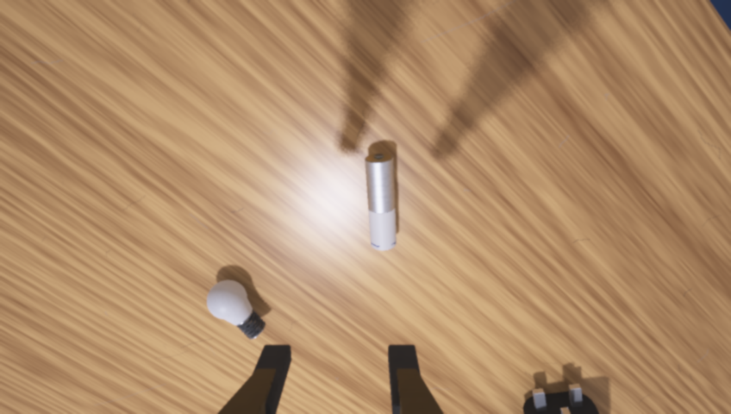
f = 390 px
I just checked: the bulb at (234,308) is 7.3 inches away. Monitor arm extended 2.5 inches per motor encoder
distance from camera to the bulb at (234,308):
7.3 inches.
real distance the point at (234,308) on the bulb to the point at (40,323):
5.1 inches.
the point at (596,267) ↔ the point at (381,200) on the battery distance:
4.2 inches.
